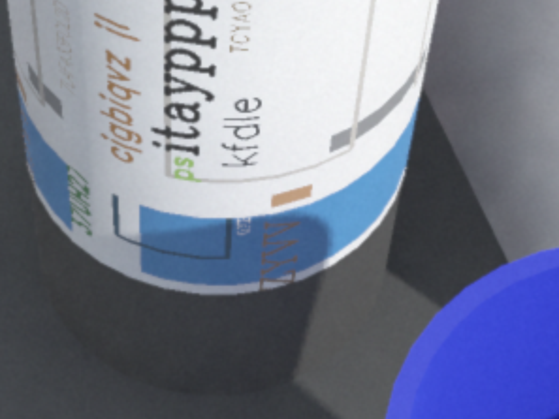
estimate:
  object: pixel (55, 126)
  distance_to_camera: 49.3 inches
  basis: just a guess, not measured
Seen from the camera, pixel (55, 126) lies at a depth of 11.2 inches.
